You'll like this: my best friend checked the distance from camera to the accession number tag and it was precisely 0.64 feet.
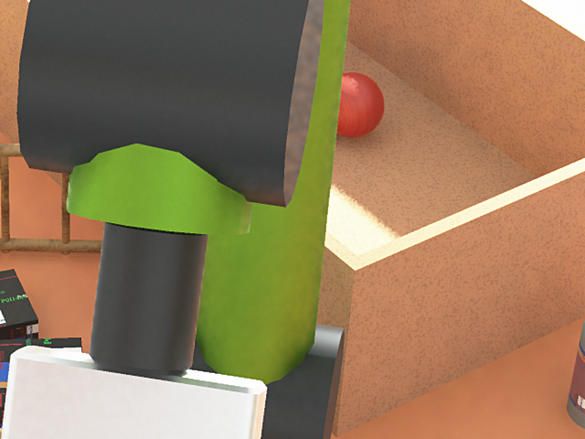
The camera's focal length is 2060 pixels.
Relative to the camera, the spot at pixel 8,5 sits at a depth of 6 feet.
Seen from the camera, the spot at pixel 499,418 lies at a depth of 6 feet.
